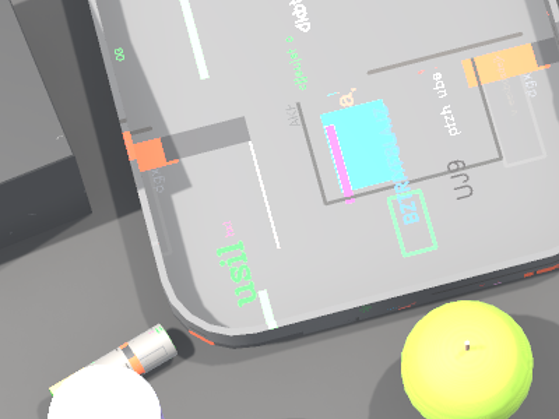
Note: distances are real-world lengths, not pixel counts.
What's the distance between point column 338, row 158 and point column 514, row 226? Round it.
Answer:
approximately 0.1 m
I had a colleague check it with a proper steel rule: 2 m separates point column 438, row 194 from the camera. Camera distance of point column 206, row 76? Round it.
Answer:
approximately 2 m
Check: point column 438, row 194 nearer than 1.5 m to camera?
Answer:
no
